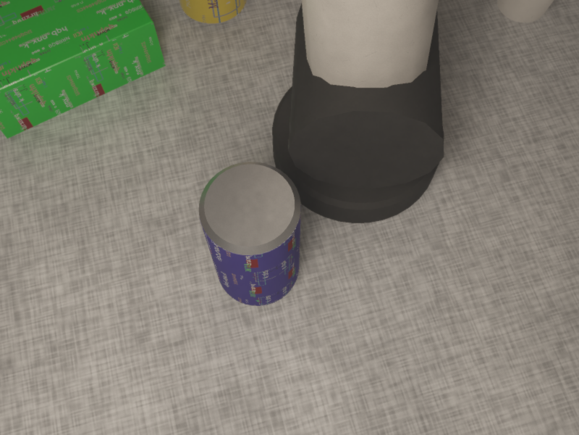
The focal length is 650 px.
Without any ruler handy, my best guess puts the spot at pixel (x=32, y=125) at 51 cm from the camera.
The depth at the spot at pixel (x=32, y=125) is 58 cm.
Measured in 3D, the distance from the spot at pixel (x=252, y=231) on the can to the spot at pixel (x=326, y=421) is 17 cm.
